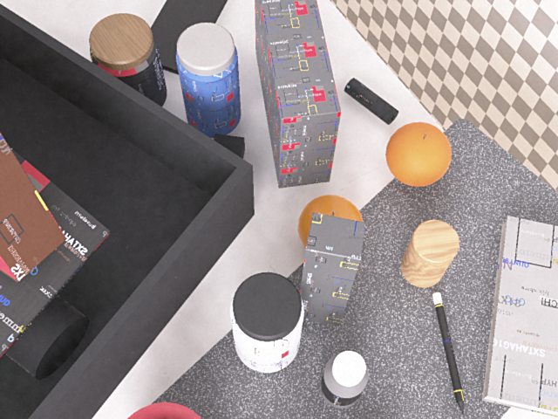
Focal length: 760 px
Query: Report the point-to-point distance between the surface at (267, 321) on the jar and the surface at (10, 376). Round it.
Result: 0.3m
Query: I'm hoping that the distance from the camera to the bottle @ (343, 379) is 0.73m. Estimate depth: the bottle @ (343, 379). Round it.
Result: 0.7m
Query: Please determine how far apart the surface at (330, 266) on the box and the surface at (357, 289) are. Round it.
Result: 0.18m
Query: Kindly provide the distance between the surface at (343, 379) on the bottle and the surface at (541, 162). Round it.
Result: 0.69m
